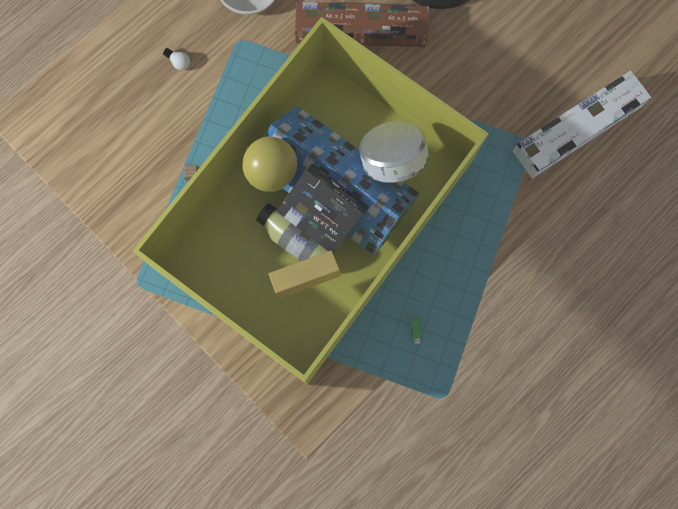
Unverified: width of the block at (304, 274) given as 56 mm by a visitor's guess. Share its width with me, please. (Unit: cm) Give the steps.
Depth ≈ 101.9 cm
Edges: (300, 262), (309, 287)
Size in the image = √((309 − 300)² + (287 − 262)²) = 27 px
Focal length ≈ 820 px
True size = depth × size in the image / focal length = 101.9 × 27 / 820 = 3.4 cm
